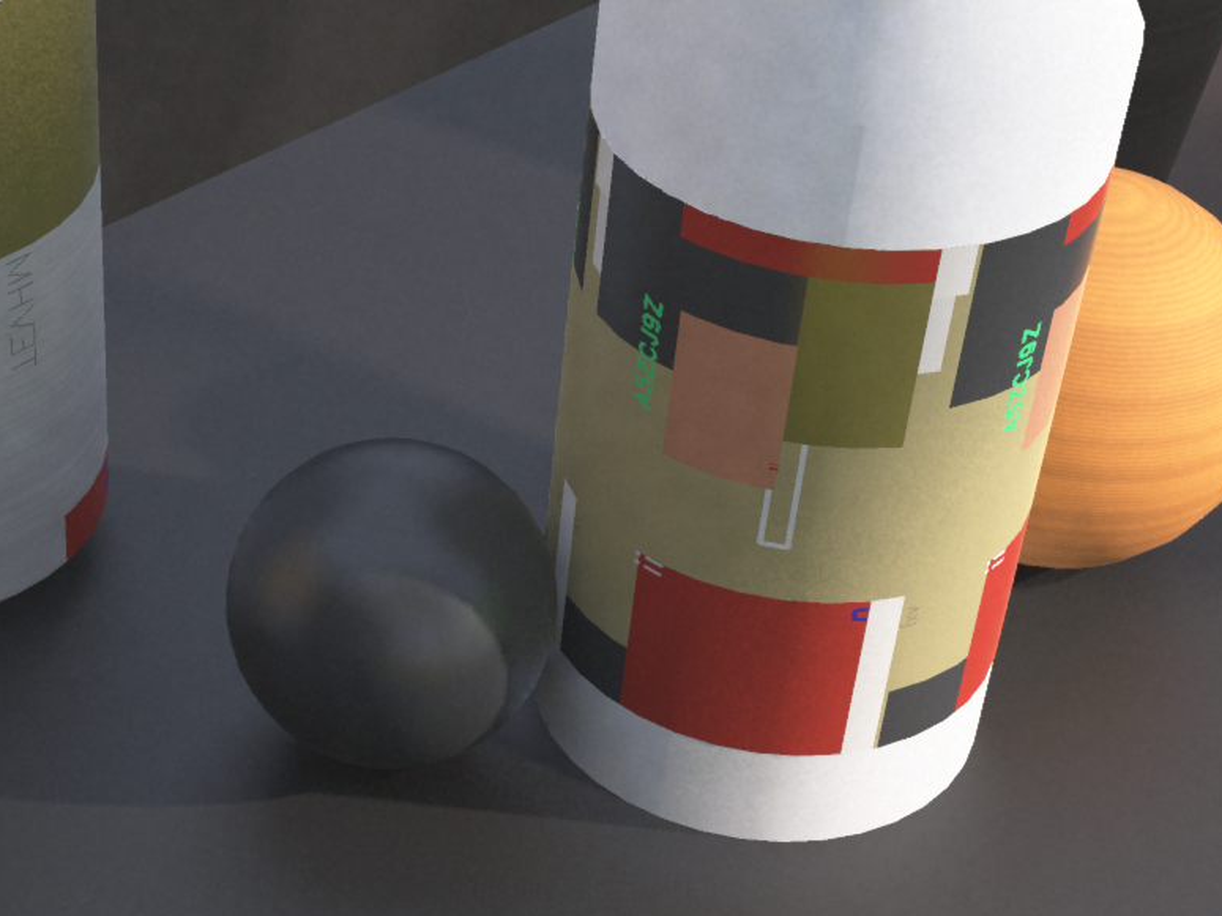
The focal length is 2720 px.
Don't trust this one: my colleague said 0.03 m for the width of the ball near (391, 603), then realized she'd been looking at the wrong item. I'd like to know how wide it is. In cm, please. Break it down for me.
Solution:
Depth ≈ 34.3 cm
Edges: (226, 603), (555, 603)
Span in pixels = 555 - 226 = 329 px
True span = depth · span in pixels / focal length = 34.3 · 329 / 2720 = 4.1 cm
